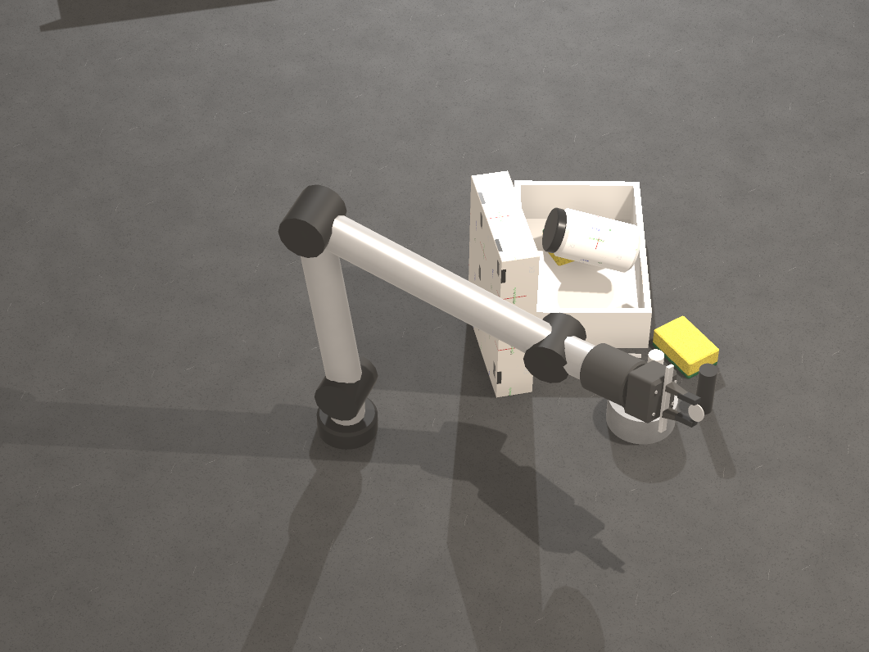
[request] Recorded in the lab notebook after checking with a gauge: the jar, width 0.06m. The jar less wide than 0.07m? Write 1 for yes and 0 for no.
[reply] 1
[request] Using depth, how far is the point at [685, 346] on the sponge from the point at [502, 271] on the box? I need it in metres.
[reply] 0.3
